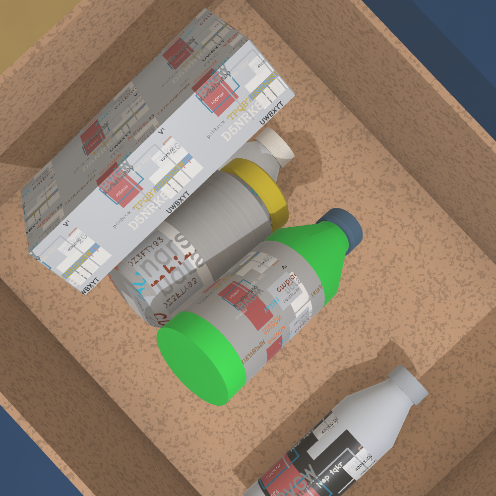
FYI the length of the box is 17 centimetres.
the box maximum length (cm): 17
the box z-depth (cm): 40
